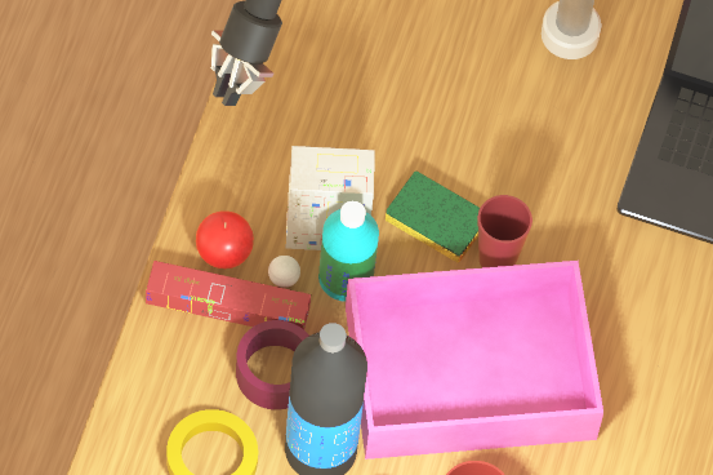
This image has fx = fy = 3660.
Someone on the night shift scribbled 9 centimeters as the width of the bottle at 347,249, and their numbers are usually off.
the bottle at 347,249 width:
7 centimeters
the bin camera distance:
451 centimeters
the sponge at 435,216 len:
11 centimeters
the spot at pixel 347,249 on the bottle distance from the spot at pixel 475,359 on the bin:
22 centimeters
